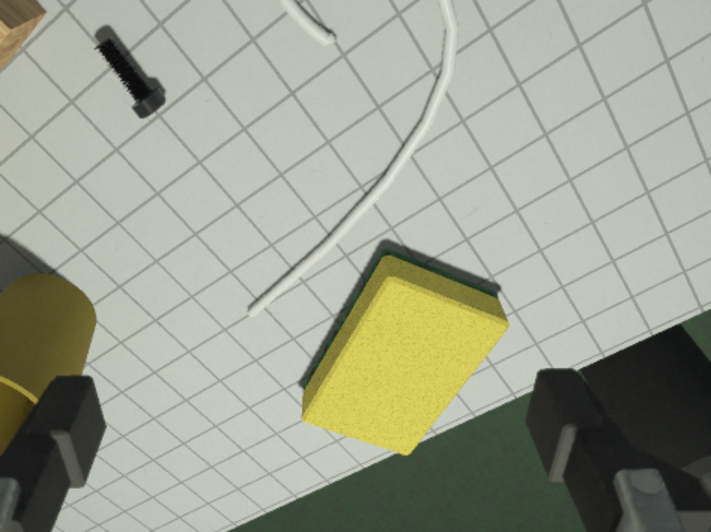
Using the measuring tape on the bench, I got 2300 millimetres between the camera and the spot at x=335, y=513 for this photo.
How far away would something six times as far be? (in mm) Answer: That would be 13800 millimetres.
